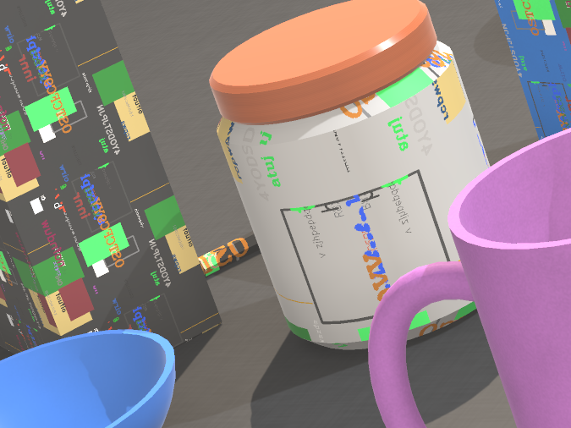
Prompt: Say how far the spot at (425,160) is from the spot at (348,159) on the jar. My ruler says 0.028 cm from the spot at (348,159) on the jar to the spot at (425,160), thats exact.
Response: About 0.028 meters, going by the photo. Is 0.028 cm a typo?

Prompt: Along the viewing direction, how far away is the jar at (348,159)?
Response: 0.798 meters

